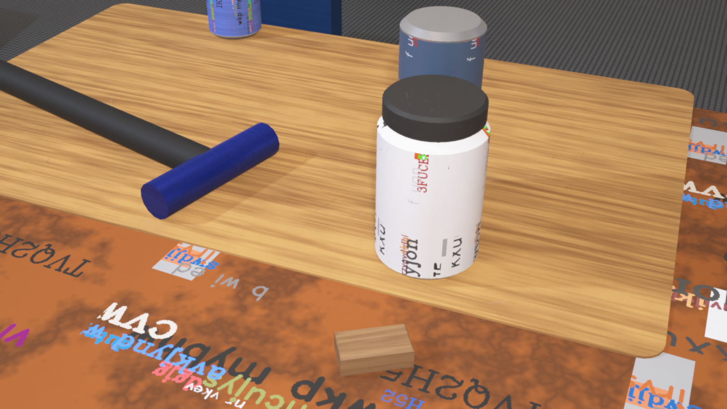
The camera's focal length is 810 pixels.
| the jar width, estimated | 2.5 in. |
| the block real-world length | 1.6 in. |
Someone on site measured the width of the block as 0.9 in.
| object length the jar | 4.5 in. |
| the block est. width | 0.9 in. |
